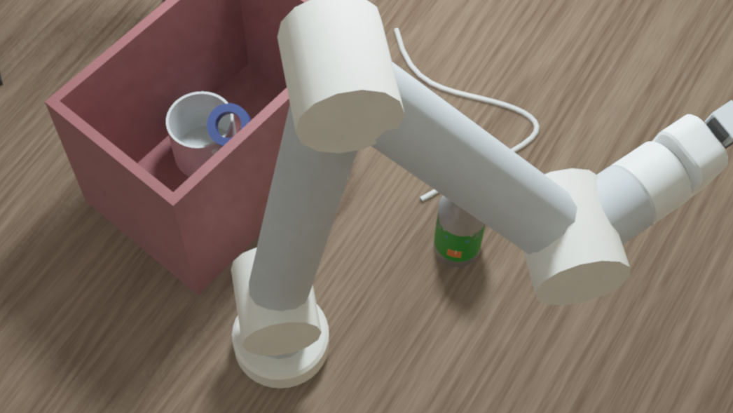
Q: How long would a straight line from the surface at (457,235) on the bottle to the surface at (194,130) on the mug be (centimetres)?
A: roughly 38.7 cm
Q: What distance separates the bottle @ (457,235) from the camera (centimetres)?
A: roughly 132.8 cm
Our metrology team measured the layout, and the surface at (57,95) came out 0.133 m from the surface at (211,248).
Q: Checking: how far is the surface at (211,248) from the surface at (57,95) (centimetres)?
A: 13.3 cm
